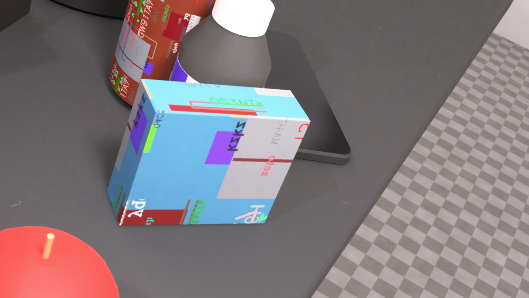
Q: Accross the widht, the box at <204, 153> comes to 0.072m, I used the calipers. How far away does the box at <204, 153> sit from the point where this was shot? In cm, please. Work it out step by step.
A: Physical size ≈ 7.2 cm (from the question)
Endpoints: (119, 151), (290, 164)
Size in the image = √((290 - 119)² + (164 - 151)²) = 171 px
Focal length ≈ 820 px
Depth = focal length × physical size / size in the image = 820 × 7.2 / 171 = 34.5 cm
